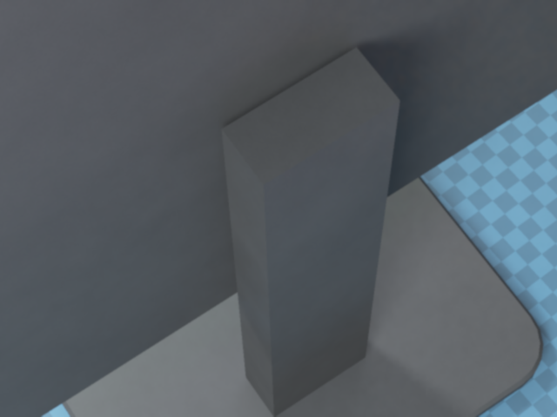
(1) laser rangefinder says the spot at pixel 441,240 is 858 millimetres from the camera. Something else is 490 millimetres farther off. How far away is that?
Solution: 1348 millimetres
